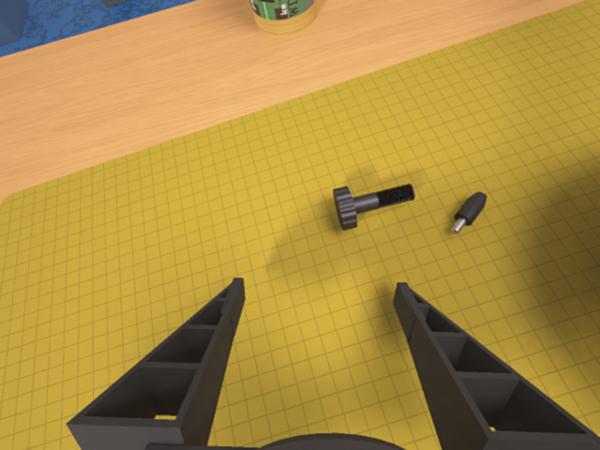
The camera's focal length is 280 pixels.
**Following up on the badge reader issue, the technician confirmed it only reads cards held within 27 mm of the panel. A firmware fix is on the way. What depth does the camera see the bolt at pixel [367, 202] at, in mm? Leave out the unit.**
183

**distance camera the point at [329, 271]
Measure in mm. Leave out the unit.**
190

